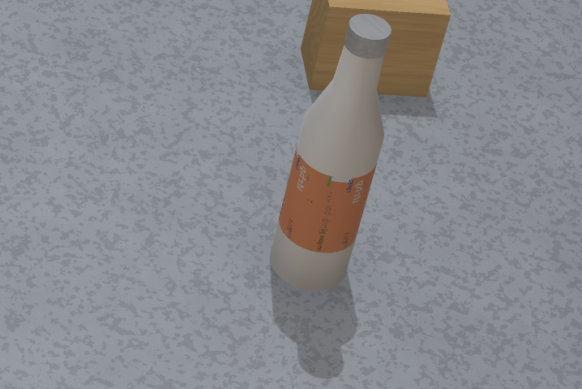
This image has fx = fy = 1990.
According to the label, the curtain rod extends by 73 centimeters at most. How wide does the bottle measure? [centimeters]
Probably around 6 centimeters.
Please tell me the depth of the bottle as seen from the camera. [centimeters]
Roughly 144 centimeters from the viewpoint.
